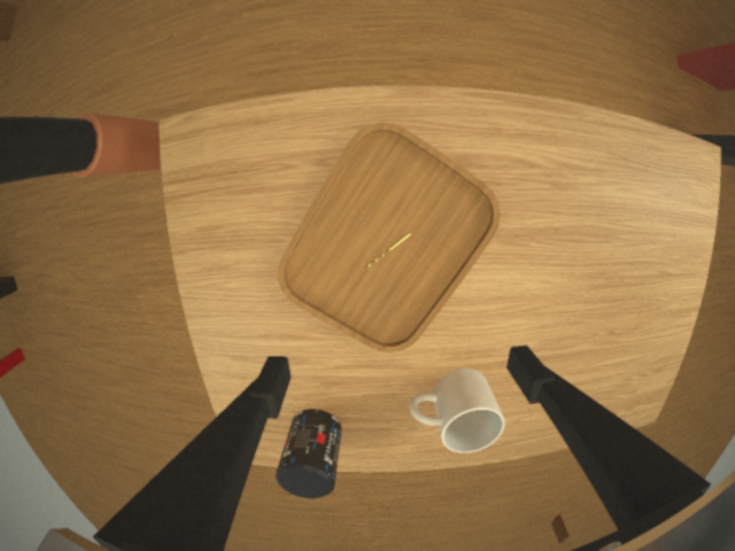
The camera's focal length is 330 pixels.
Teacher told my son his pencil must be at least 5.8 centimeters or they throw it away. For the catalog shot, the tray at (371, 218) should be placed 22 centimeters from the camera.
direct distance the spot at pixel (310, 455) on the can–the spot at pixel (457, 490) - 192.9 centimeters
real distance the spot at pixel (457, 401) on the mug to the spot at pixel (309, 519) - 229.9 centimeters
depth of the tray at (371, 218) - 34.2 centimeters
